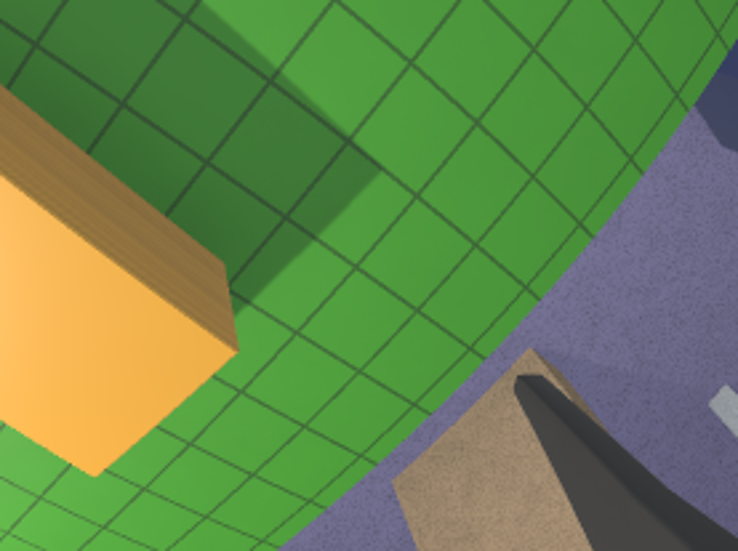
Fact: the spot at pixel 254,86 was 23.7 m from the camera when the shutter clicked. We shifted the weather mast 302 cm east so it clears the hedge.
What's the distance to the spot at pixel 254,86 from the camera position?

About 23.7 cm, going by the photo. Is 23.7 m a typo?

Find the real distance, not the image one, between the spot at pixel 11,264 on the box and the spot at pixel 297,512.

22.9 cm

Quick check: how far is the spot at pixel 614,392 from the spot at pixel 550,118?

166.6 cm

